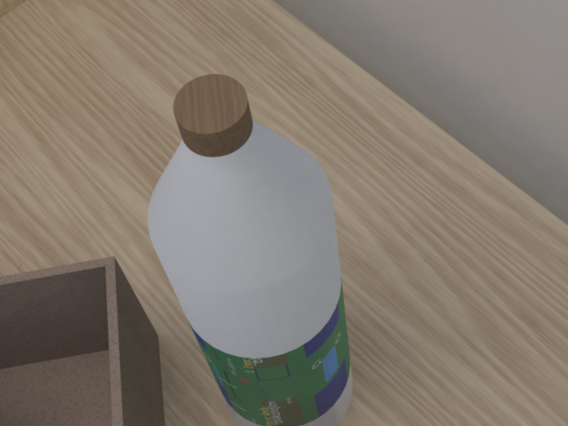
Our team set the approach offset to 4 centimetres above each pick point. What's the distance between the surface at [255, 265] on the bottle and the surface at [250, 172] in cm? ~4.5 cm
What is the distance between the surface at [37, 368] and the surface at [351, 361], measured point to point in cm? ~22.5 cm
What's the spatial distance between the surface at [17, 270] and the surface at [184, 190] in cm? ~35.4 cm
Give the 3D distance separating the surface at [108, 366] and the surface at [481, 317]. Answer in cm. ~26.6 cm
